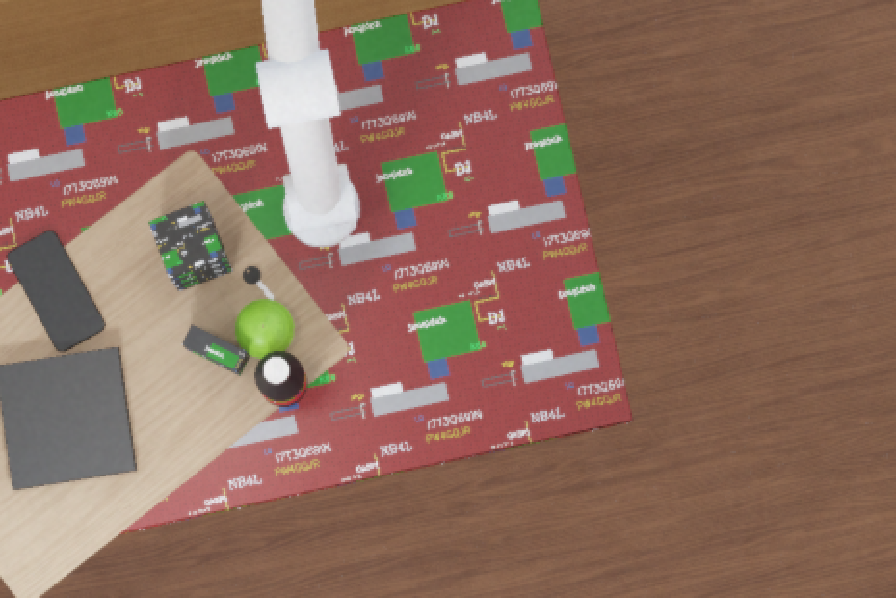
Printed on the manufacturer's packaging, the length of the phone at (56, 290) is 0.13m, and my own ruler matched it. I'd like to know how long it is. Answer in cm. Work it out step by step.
True size ≈ 13.0 cm (as stated)
There's nothing to calculate: the length is 13.0 cm.
